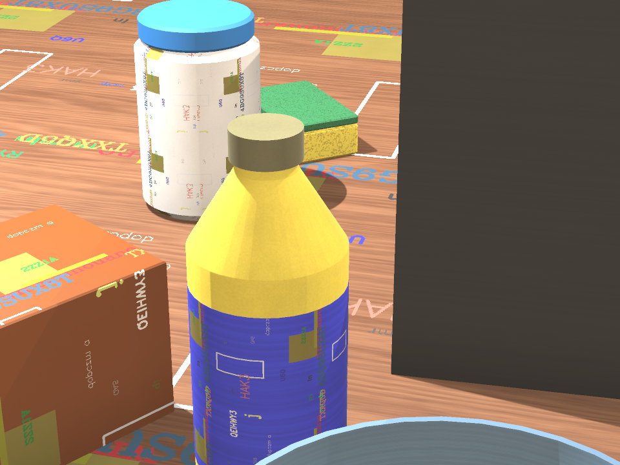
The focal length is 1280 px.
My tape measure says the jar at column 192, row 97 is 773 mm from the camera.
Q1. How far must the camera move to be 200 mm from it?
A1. 573 mm

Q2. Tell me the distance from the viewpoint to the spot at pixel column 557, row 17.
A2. Around 555 mm

